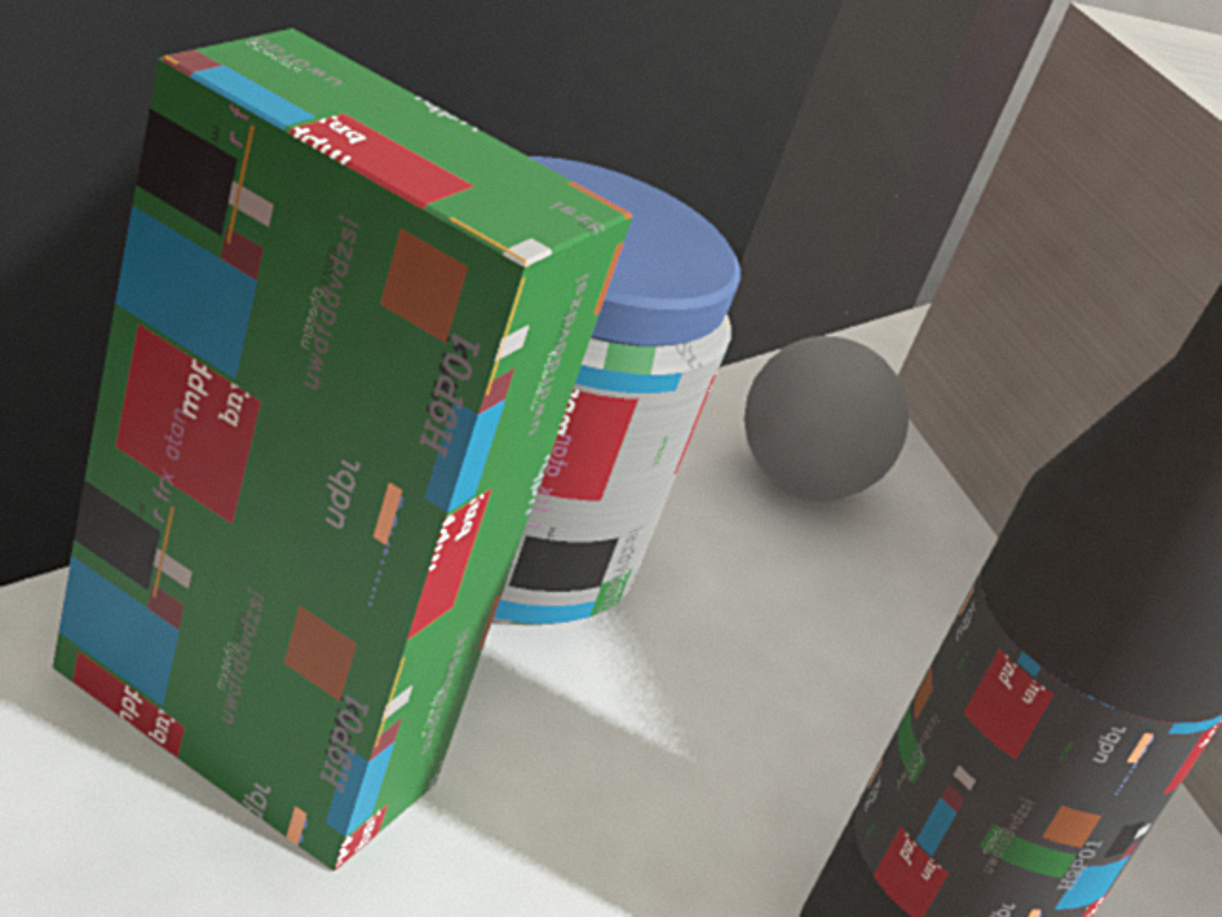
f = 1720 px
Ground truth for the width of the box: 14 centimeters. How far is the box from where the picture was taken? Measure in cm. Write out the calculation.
True span = 14.0 cm (as stated)
Opposite edges: (103, 377), (525, 523)
Span in the image = √((525 - 103)² + (523 - 377)²) = 447 px
Depth = focal length × true span / span in the image = 1720 × 14.0 / 447 = 53.9 cm
